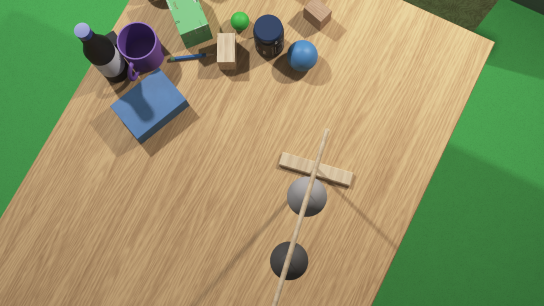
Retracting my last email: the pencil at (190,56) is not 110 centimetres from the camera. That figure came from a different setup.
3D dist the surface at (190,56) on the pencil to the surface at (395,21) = 47.4 centimetres
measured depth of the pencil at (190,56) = 133.5 centimetres
